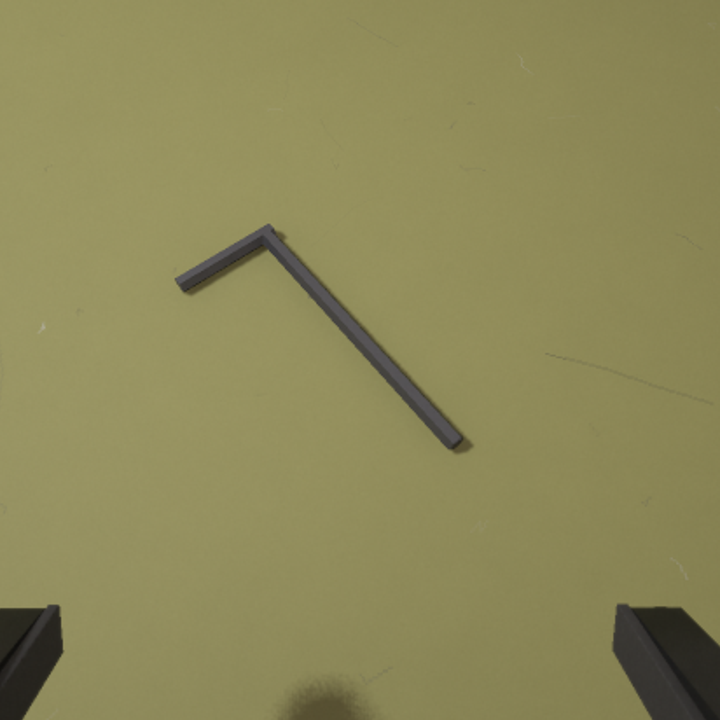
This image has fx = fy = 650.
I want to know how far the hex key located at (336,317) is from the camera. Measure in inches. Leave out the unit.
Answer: 6.1
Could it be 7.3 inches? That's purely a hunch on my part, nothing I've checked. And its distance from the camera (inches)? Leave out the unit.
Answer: 6.1
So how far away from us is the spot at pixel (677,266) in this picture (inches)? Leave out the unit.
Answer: 6.5
